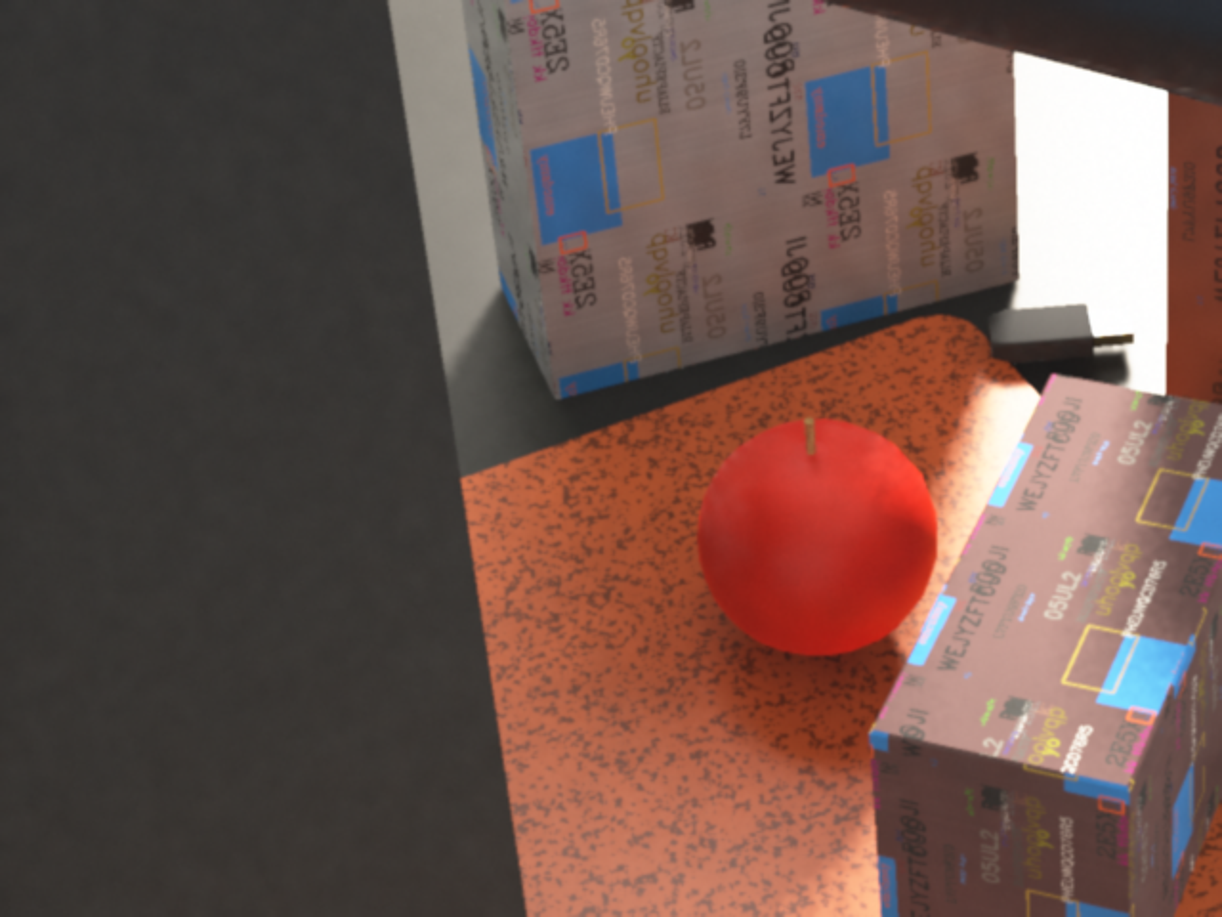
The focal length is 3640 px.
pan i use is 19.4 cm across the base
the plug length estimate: 4.1 cm
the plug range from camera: 104.1 cm
